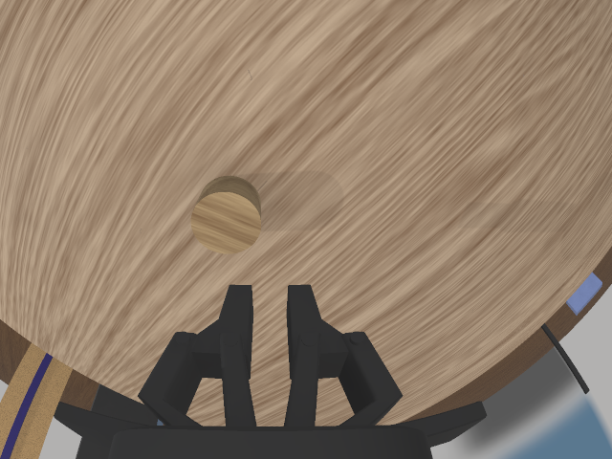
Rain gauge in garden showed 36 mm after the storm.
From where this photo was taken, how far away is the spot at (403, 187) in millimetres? 167 mm
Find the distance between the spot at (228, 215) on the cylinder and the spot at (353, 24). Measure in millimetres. 117 mm
